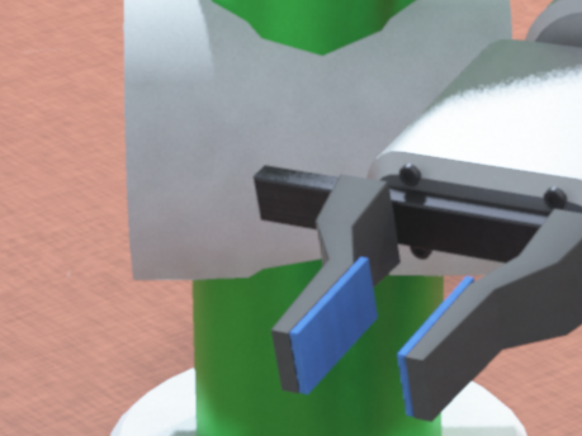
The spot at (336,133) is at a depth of 79.6 cm.
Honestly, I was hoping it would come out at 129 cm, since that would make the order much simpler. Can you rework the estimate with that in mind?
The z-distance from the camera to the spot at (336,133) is 79.6 cm.
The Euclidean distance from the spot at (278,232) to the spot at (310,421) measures 6.6 cm.
